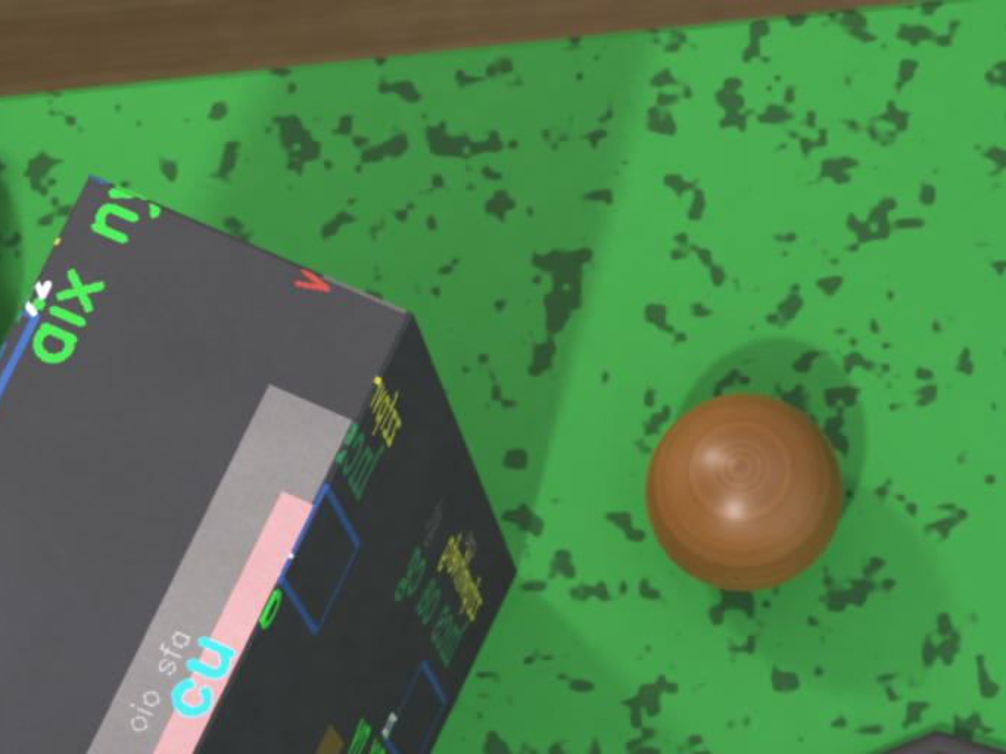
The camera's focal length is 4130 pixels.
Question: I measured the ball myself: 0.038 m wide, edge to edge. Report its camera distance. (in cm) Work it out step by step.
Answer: Real size = 3.8 cm (as stated)
Opposite edges: (674, 422), (814, 562)
Size in pixels = √((814 − 674)² + (562 − 422)²) = 198 px
Depth = focal length × real size / size in pixels = 4130 × 3.8 / 198 = 79.3 cm
